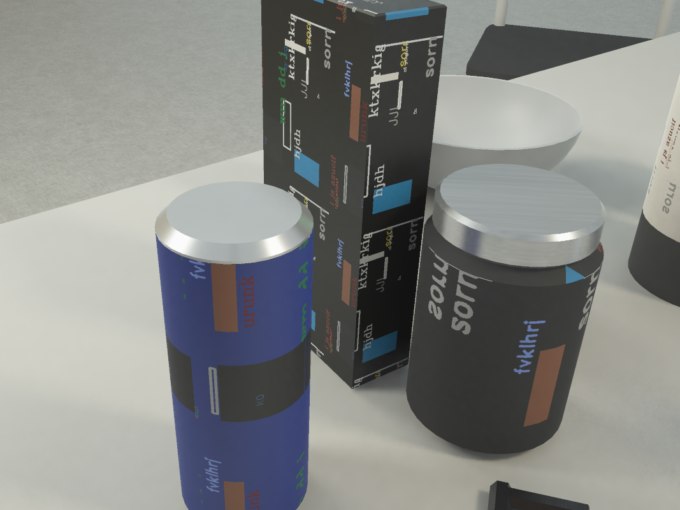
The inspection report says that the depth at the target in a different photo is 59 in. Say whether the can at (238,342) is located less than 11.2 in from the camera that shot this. Yes
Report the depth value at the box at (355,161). 12.5 in
